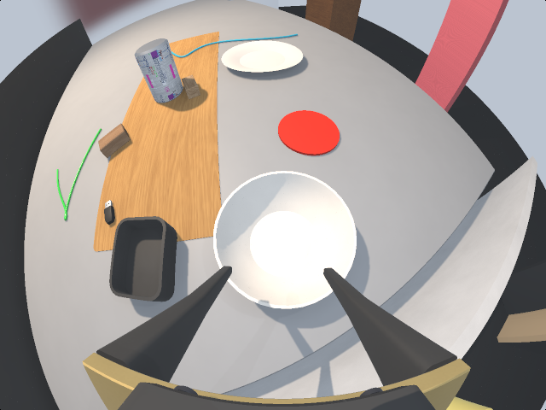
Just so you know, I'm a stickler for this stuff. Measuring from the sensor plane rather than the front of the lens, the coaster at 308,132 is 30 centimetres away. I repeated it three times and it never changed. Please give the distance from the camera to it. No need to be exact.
It's 30 centimetres away.
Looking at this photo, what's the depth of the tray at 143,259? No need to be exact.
The depth is 22 centimetres.
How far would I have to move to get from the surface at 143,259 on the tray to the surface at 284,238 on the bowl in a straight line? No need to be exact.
I get 17 centimetres.
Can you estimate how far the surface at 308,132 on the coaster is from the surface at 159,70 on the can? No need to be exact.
Straight line: 28 centimetres.
